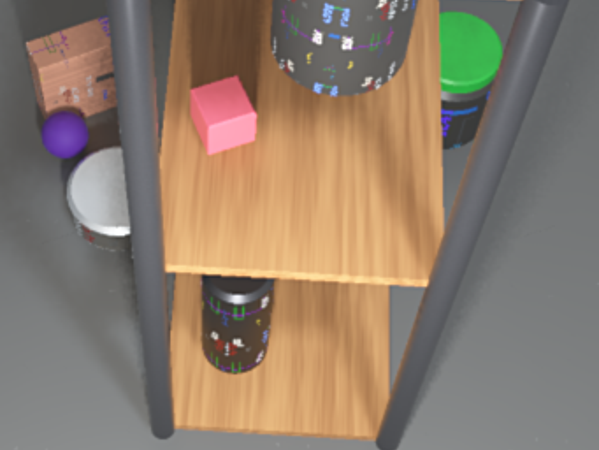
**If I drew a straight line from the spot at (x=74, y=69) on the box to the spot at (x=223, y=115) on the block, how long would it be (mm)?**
331

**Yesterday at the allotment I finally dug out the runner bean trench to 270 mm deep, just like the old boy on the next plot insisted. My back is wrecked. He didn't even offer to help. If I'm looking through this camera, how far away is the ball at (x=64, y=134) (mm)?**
1087

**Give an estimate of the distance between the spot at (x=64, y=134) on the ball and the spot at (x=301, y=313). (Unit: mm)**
251

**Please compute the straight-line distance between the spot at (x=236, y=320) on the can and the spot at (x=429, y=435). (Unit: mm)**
194

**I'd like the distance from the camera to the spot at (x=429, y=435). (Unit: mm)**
1015

